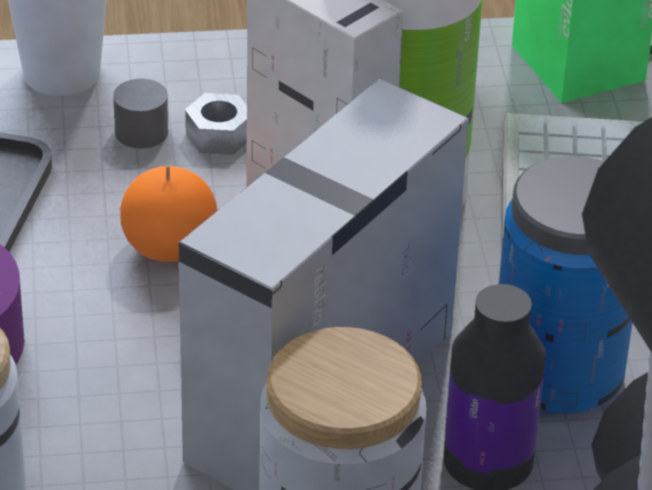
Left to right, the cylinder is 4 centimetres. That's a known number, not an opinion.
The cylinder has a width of 4 centimetres.
